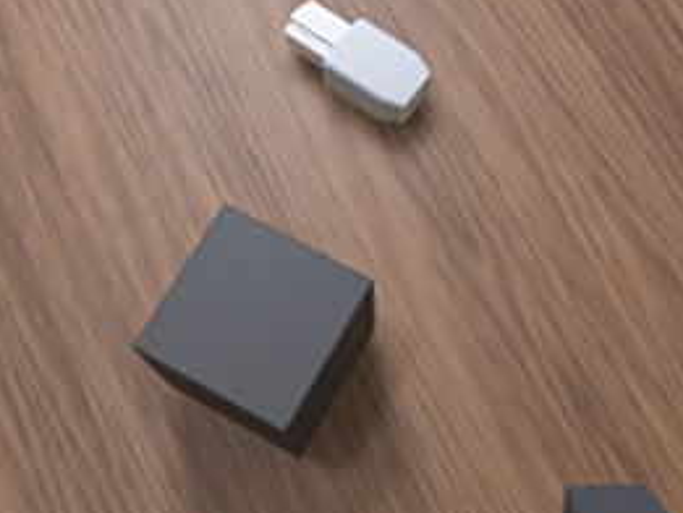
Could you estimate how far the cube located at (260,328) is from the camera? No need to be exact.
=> around 8 in
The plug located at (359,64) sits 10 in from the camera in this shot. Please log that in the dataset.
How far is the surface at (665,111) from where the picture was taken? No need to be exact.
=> around 10 in
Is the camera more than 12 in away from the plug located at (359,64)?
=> no
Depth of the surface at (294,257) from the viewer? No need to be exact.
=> around 8 in
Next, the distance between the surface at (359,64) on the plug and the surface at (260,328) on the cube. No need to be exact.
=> around 3 in
